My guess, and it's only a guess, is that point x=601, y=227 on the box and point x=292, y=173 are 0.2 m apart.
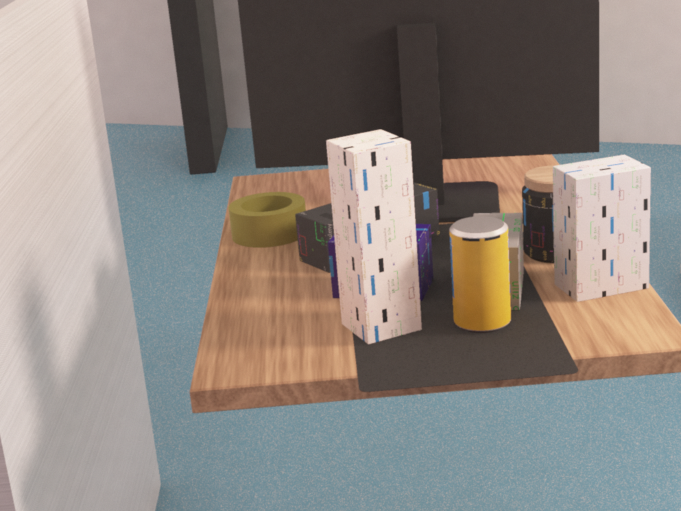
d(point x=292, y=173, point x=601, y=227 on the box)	0.76 m.
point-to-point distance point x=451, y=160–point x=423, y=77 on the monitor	0.35 m.
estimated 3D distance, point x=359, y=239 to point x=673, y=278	1.91 m.
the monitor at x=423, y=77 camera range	1.68 m.
